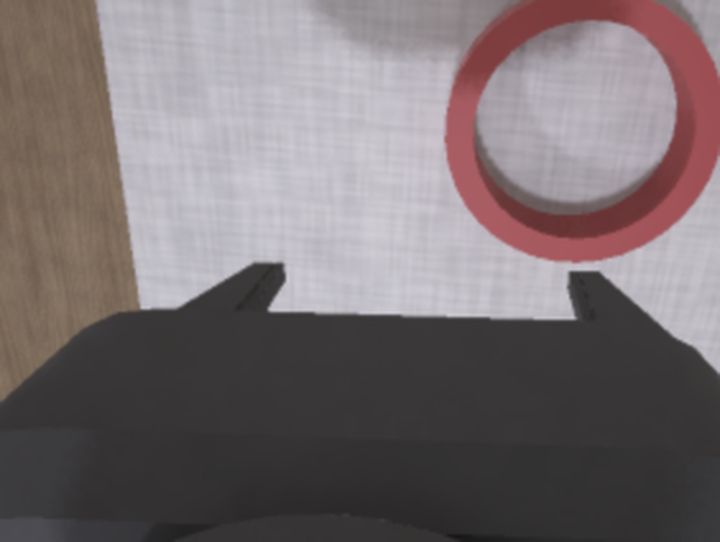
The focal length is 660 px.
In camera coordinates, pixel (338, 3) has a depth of 23.4cm.
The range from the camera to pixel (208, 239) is 28.4cm.
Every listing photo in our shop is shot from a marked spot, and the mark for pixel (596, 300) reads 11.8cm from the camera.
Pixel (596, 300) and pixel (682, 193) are 12.7cm apart.
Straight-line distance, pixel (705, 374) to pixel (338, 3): 20.4cm.
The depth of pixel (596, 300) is 11.8cm.
